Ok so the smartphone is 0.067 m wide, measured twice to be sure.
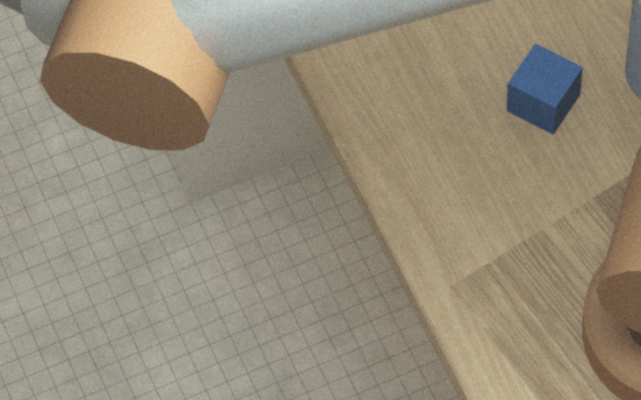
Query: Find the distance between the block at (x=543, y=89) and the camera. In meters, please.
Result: roughly 1.92 m
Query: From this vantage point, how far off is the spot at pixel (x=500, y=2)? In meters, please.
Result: roughly 2 m
